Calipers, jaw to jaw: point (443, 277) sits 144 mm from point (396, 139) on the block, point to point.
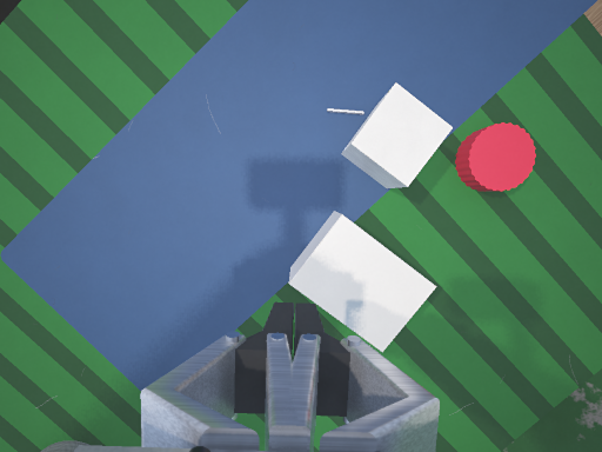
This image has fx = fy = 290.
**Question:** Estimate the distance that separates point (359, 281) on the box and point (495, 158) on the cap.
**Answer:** 155 mm.

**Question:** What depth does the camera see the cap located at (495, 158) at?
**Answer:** 238 mm.

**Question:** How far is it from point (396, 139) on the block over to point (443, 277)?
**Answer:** 144 mm.

